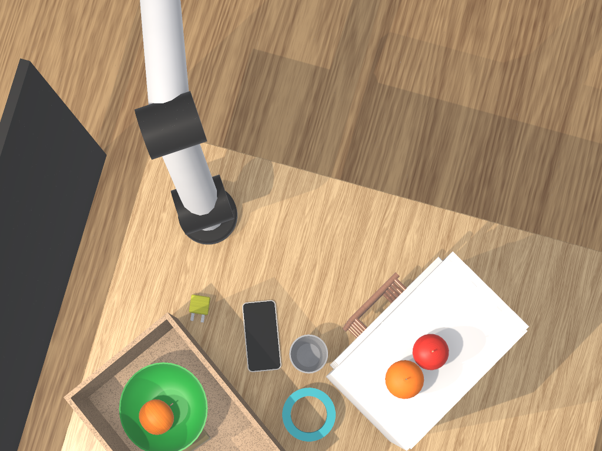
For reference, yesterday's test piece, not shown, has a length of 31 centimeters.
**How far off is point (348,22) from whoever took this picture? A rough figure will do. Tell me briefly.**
Point (348,22) is at a depth of 363 centimeters.

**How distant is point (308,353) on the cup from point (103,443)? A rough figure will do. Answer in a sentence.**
Measured point to point, point (308,353) on the cup and point (103,443) are 49 centimeters apart.

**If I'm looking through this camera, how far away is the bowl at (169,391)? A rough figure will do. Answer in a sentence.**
The distance between the lens and the bowl at (169,391) is 275 centimeters.

